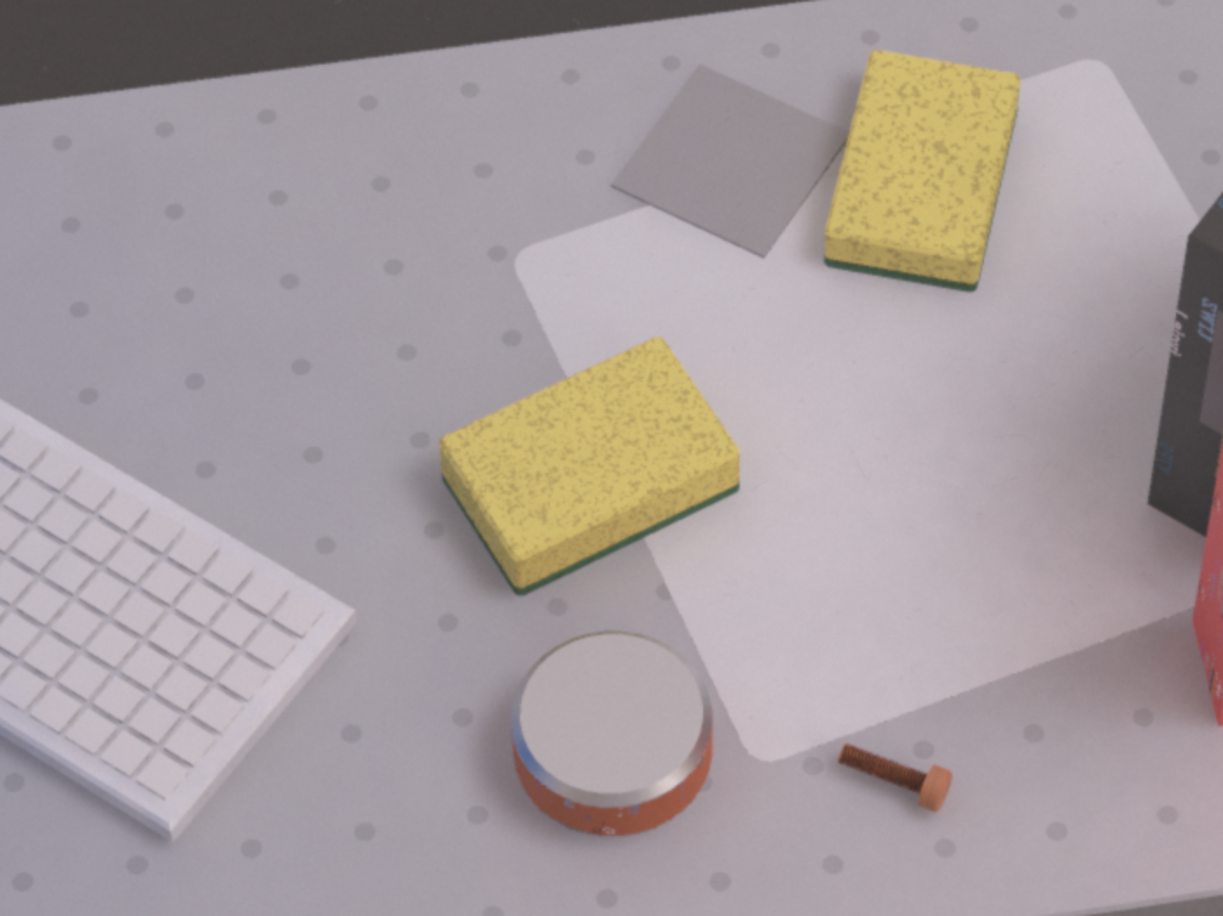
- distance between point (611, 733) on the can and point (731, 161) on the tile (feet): 1
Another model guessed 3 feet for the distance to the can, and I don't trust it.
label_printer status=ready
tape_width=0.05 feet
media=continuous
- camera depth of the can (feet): 6
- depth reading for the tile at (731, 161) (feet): 7
